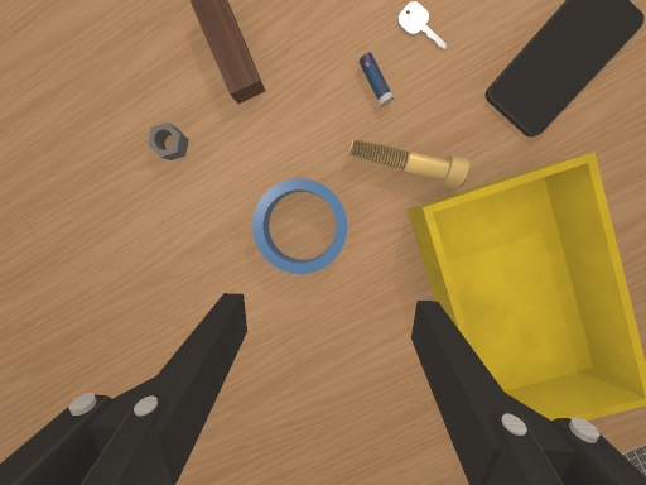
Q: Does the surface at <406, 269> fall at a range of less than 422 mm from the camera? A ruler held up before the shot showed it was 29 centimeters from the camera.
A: yes
